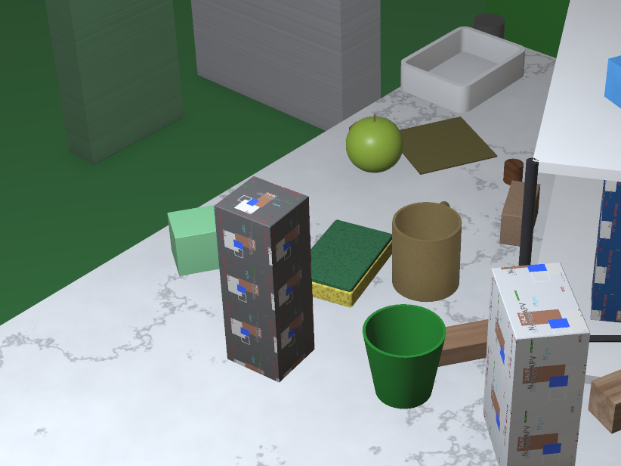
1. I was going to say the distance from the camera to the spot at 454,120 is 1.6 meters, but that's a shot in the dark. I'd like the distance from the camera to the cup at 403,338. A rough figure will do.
1.3 meters.
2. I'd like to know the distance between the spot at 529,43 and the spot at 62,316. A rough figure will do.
1.6 meters.
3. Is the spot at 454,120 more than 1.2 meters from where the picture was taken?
Yes.
